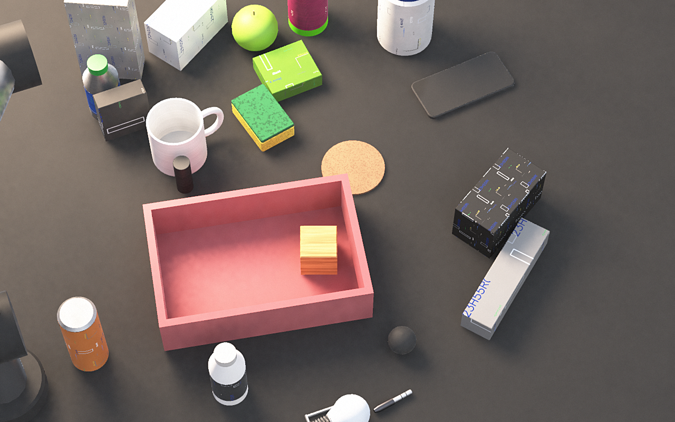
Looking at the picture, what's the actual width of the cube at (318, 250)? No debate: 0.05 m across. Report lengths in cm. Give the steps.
True size = 5.0 cm (your figure)
So the width is 5.0 cm.
